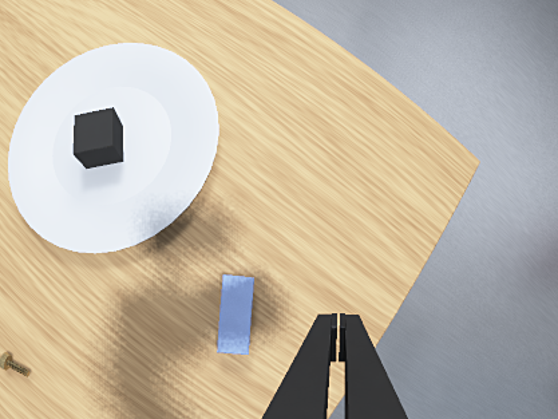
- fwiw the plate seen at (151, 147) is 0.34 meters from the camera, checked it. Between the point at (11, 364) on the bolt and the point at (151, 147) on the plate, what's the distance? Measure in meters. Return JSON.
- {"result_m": 0.247}
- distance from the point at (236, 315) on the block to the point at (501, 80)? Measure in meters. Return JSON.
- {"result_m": 1.314}
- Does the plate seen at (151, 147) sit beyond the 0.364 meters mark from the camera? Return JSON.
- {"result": false}
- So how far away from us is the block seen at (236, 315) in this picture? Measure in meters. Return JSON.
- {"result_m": 0.29}
